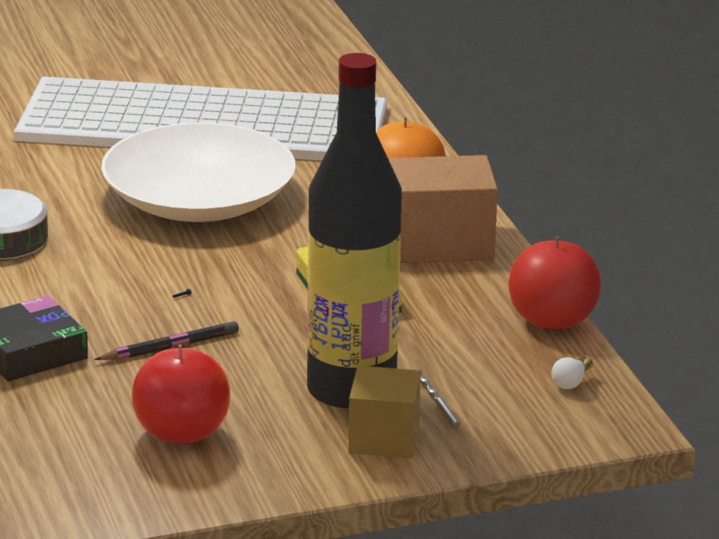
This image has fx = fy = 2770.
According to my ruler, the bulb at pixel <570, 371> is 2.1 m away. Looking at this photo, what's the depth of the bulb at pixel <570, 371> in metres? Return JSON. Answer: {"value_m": 2.1}
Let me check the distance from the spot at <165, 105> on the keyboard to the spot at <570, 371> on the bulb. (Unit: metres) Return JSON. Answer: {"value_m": 0.58}
